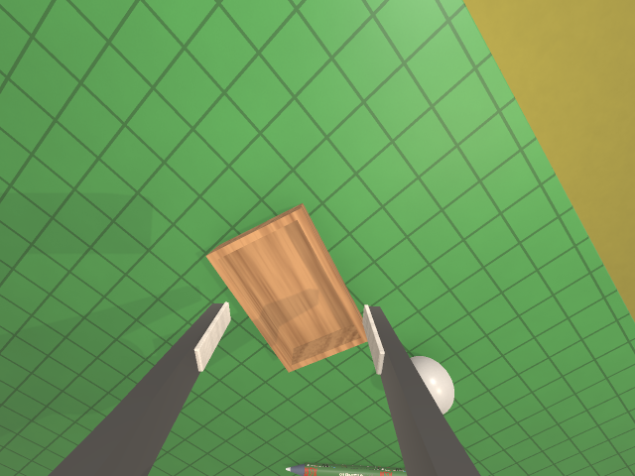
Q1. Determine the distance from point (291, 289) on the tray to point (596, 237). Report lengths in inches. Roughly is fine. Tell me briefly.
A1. Roughly 66in in a straight line.

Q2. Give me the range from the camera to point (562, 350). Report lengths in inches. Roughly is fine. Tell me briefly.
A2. Its depth is about 8in.

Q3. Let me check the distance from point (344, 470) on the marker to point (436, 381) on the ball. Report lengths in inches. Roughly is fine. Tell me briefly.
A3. Somewhere around 6in.

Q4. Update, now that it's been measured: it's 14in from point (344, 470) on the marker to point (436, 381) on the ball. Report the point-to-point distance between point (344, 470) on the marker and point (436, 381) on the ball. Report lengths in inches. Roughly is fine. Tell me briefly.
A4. 14in

